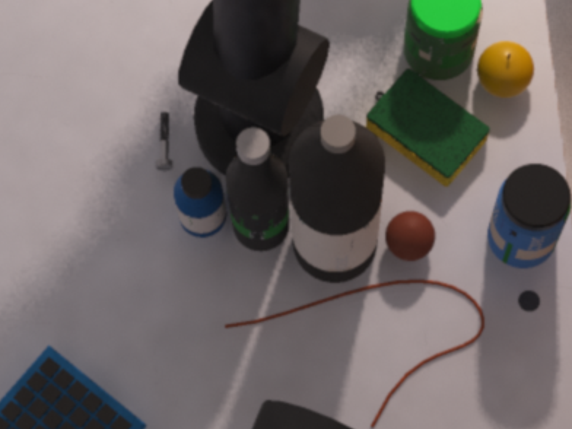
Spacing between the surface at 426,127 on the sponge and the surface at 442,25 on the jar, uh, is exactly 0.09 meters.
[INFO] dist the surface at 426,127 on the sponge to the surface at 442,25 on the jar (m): 0.09
